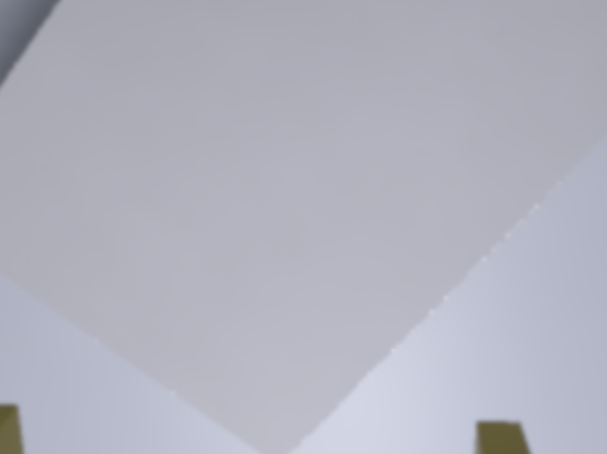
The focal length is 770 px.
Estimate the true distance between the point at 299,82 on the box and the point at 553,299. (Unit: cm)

15.2 cm

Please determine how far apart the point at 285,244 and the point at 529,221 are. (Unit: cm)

10.6 cm

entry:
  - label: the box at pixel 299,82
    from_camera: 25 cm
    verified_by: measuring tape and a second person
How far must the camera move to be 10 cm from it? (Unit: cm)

15 cm

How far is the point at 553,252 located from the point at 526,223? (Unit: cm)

1.7 cm

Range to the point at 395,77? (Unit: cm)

24.5 cm

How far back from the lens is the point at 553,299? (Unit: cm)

32.5 cm

